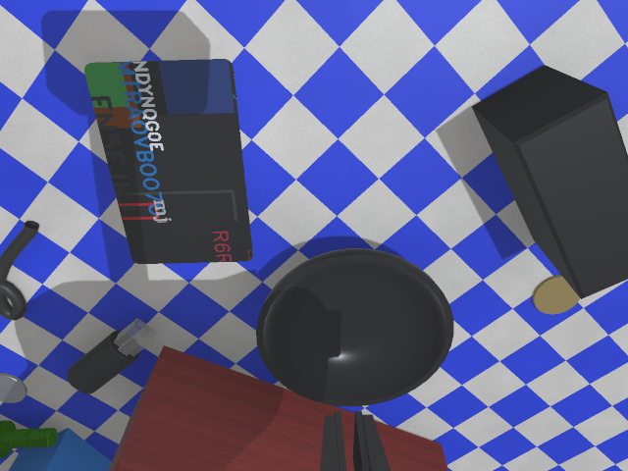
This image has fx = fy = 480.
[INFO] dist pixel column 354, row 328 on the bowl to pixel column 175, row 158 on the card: 113 mm
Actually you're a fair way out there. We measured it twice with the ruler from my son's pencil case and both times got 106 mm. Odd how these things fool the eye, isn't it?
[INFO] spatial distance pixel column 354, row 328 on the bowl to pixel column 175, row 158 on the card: 106 mm
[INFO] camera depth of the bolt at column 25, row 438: 240 mm
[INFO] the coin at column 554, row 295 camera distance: 209 mm
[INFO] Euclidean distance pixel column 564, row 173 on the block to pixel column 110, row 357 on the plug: 191 mm
